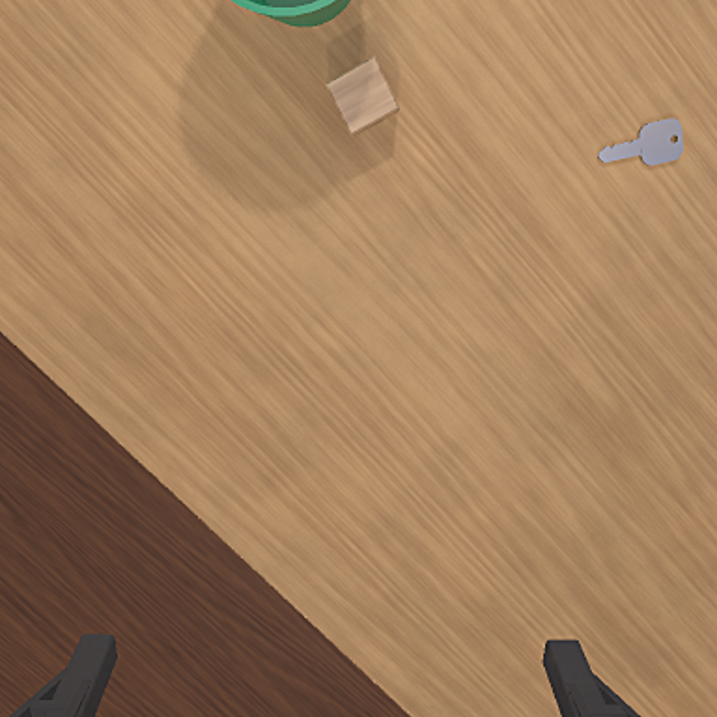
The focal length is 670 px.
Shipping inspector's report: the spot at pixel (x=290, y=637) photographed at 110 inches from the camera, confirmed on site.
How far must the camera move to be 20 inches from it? 90 inches
